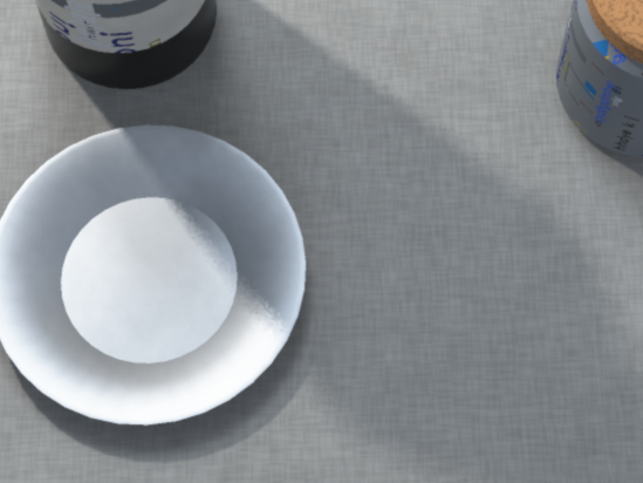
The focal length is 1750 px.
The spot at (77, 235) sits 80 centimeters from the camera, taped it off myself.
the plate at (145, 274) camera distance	79 centimeters
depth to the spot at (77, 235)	80 centimeters
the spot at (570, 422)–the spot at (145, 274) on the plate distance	20 centimeters
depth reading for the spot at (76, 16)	77 centimeters
